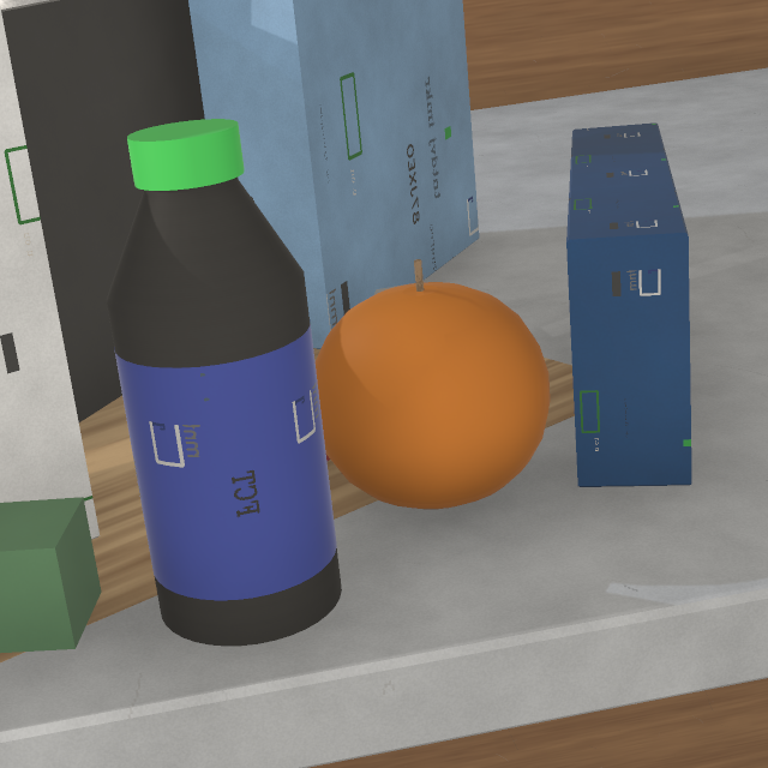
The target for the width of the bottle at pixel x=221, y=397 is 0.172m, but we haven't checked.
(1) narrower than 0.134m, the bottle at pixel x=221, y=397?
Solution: yes
